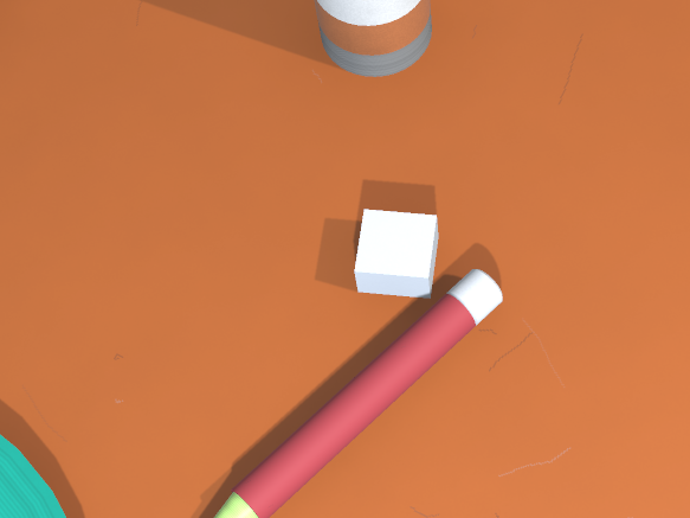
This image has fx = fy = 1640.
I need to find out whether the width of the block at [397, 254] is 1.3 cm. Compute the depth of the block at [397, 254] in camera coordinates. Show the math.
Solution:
Actual span ≈ 2.8 cm
Opposite edges: (357, 250), (435, 257)
Span in the image = √((435 − 357)² + (257 − 250)²) = 78 px
Distance from the camera = focal length × actual span / span in the image = 1640 × 2.8 / 78 = 58.9 cm
